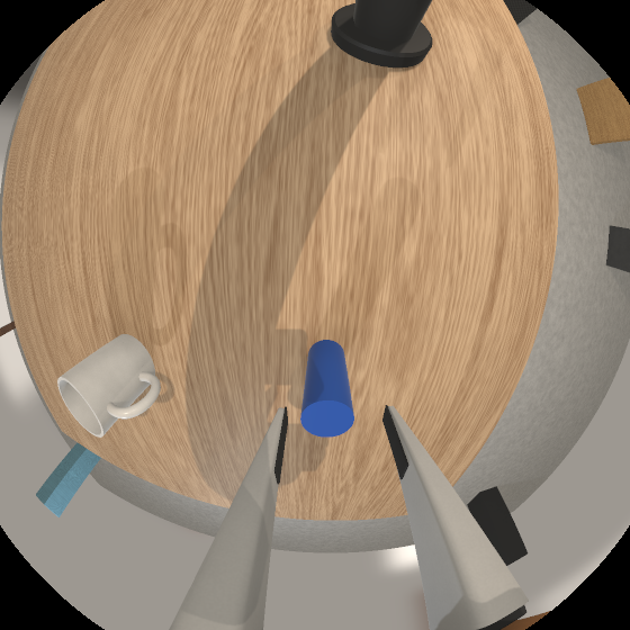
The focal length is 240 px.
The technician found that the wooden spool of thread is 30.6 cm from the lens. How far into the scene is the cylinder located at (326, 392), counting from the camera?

13 cm

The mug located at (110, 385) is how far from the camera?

14.9 cm

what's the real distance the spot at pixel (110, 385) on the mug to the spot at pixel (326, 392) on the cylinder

19.2 cm

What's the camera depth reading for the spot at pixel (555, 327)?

108.1 cm

